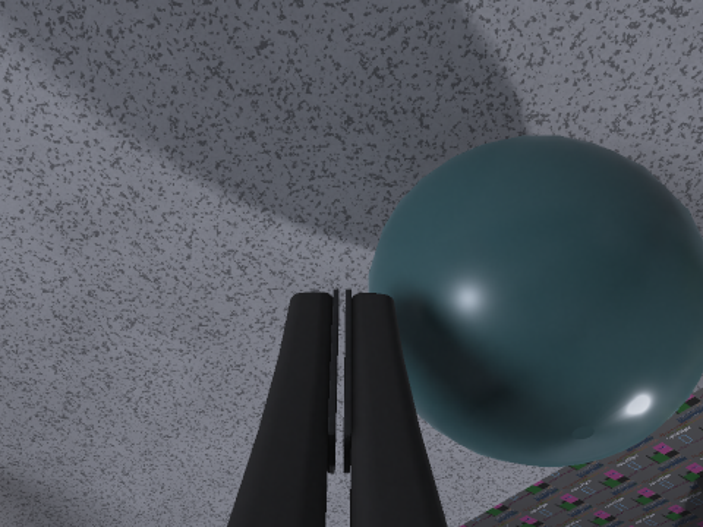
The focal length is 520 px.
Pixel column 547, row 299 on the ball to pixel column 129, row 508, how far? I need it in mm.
About 218 millimeters.
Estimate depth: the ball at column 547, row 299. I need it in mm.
About 79 millimeters.
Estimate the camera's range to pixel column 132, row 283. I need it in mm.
About 151 millimeters.
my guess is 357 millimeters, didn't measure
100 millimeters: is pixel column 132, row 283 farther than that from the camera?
Yes.
